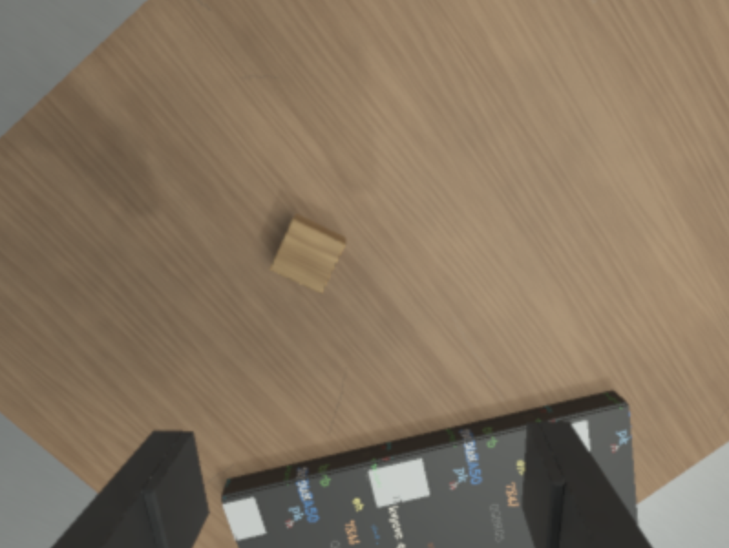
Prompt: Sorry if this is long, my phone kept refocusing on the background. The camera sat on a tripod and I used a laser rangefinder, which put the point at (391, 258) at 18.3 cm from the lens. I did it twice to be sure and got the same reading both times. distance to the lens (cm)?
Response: 18.3 cm

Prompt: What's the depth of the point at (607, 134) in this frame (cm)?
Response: Approximately 17.6 cm

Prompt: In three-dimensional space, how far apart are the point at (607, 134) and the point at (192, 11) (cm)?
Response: Approximately 14 cm

